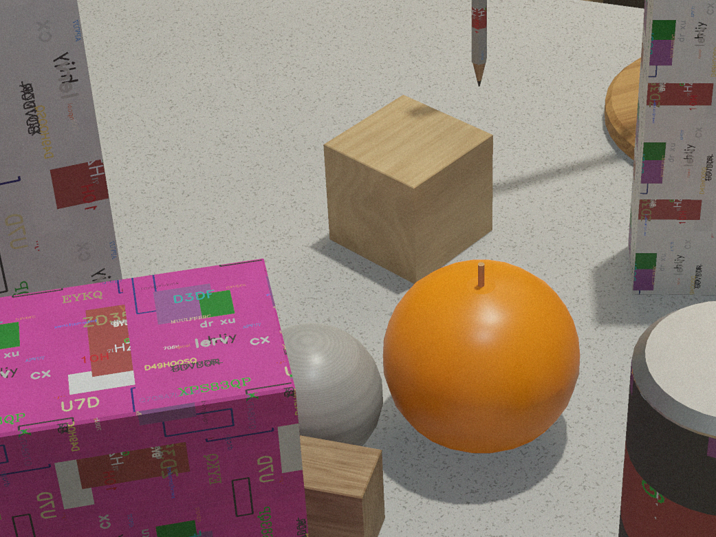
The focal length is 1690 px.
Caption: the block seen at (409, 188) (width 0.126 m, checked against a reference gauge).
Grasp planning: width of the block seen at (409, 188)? 0.126 m
